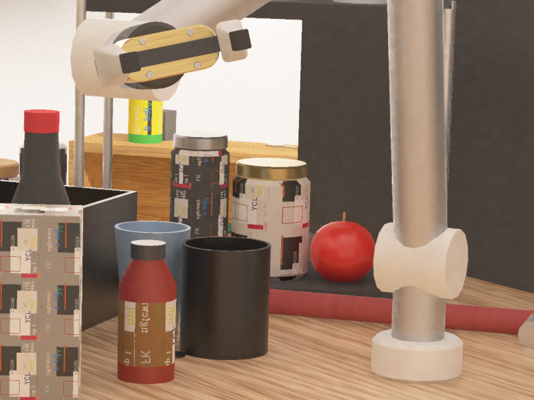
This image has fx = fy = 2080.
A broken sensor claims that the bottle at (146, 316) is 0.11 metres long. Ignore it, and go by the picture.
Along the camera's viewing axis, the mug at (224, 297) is 1.89 metres out.
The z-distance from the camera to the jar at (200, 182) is 2.19 metres.
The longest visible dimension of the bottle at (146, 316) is 0.12 metres.
